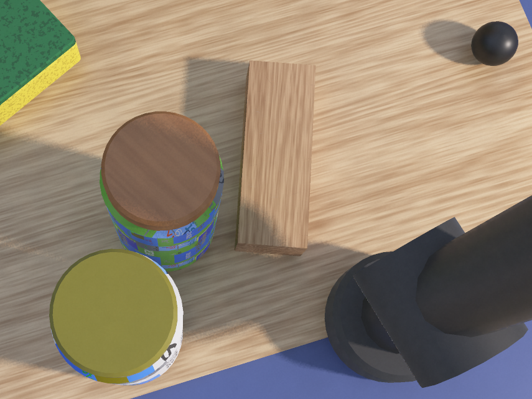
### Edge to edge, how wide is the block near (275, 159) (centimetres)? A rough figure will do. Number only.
5

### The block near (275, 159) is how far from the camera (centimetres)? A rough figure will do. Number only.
50

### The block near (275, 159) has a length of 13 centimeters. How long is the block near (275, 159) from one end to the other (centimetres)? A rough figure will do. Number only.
13

